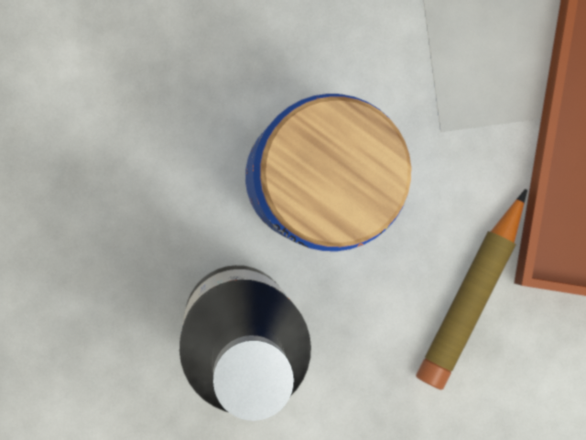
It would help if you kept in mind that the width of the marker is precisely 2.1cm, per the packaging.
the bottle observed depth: 54.8cm.
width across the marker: 2.1cm.
